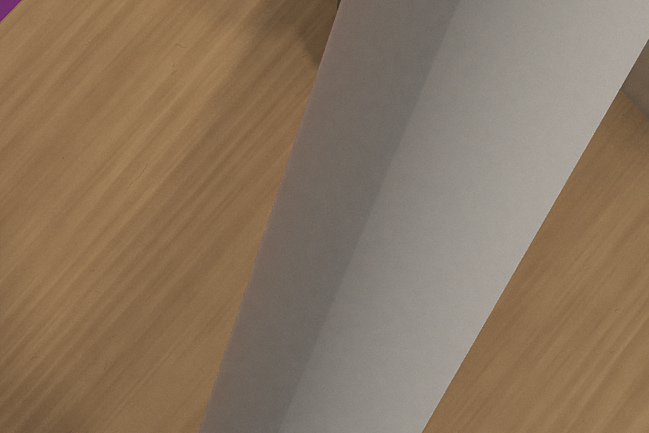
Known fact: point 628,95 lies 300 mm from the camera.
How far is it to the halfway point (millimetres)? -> 150 mm
